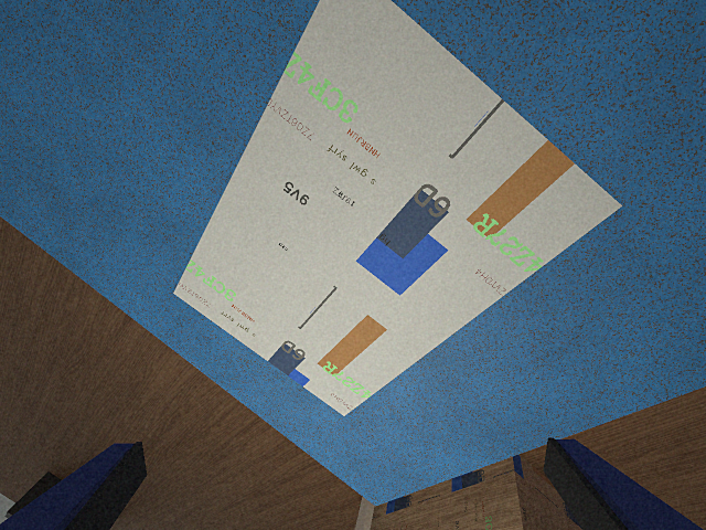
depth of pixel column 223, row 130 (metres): 0.248
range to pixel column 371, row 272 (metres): 0.272
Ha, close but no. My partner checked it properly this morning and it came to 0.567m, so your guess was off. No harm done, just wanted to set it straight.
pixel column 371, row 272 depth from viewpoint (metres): 0.567
